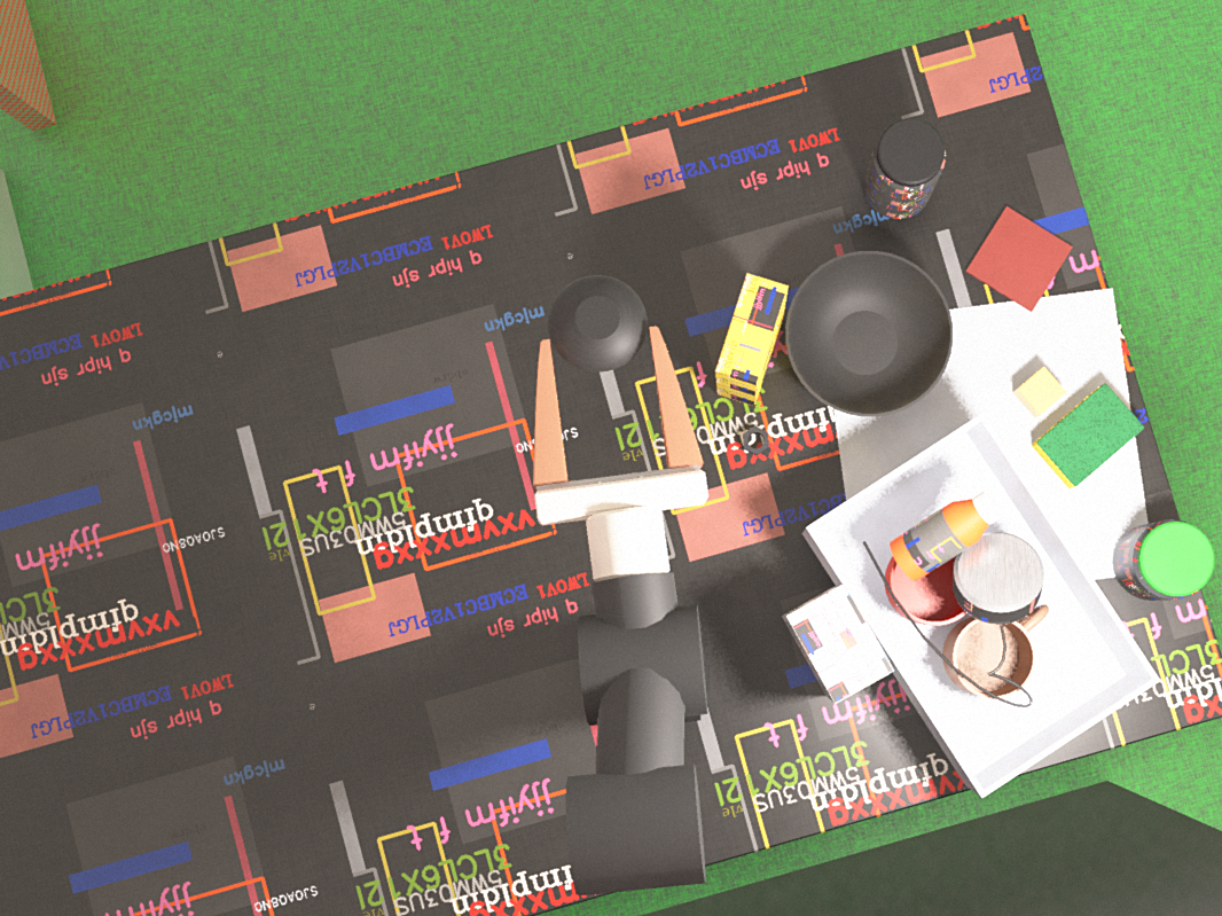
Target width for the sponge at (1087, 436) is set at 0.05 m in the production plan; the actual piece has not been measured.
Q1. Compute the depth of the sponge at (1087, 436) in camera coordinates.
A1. 1.78 m

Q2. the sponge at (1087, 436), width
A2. 0.06 m

